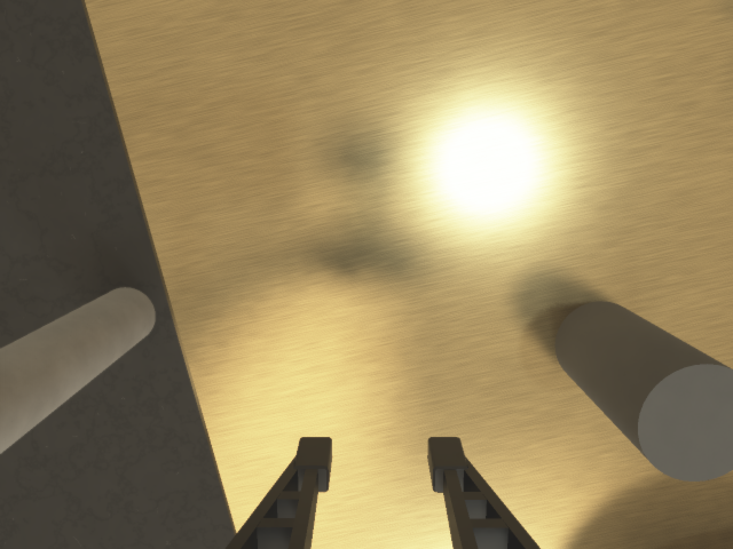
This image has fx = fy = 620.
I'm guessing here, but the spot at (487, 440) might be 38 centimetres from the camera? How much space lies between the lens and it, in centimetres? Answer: 28.9
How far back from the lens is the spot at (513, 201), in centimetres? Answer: 26.9
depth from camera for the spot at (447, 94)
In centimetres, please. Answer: 26.1
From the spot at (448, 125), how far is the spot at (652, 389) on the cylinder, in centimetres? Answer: 13.3
